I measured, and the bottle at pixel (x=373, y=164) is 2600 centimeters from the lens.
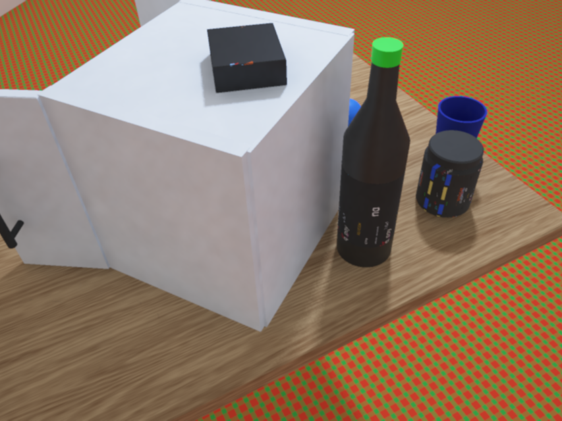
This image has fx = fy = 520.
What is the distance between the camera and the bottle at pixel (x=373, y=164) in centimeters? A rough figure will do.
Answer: About 57 centimeters, going by the photo. Is 2600 centimeters a typo?
